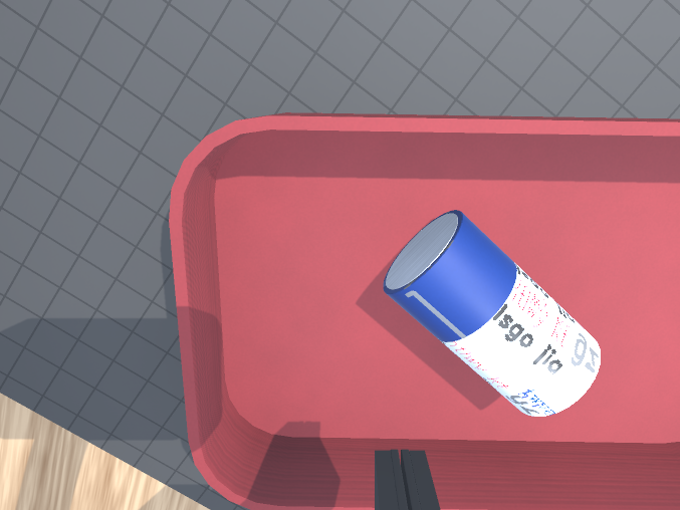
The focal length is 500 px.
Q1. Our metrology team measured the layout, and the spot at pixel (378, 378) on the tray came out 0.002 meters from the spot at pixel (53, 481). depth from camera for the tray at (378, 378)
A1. 0.18 meters or so.

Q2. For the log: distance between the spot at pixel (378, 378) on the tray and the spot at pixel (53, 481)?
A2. About 0.139 meters, going by the photo. Is 0.002 meters a typo?

